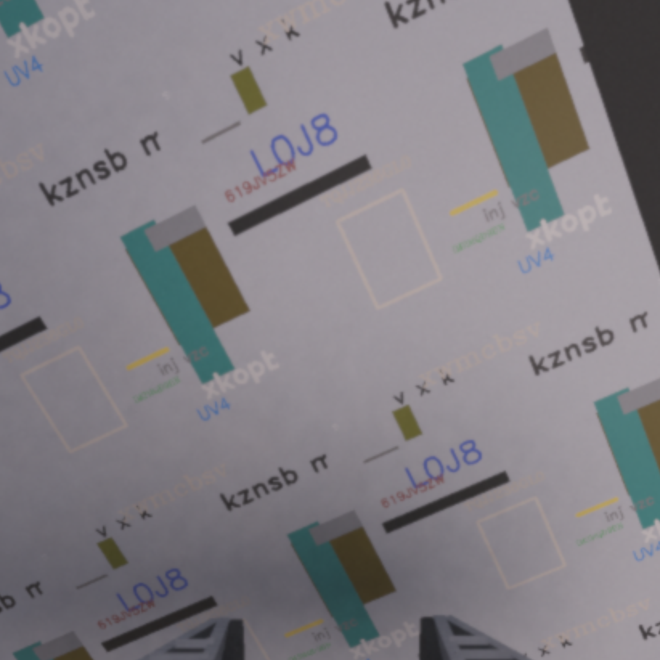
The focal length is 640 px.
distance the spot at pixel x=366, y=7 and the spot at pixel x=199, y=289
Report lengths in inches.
2
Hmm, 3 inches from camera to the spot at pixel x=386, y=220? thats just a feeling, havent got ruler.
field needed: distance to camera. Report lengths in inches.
5
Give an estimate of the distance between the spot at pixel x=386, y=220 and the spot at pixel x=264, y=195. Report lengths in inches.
1
